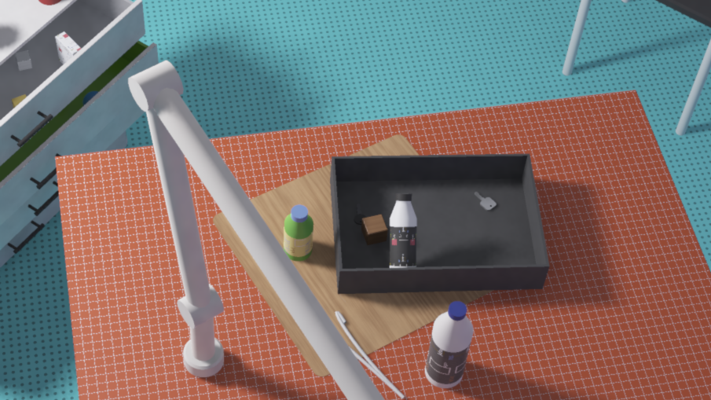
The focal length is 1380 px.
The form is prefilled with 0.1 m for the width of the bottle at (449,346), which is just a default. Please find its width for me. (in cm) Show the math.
Distance: about 232.7 cm
Edges: (431, 340), (468, 348)
Size in the image = sqrt((468 - 431)^2 + (348 - 340)^2) = 38 px
Actual size = distance * size in the image / focal length = 232.7 * 38 / 1380 = 6.4 cm
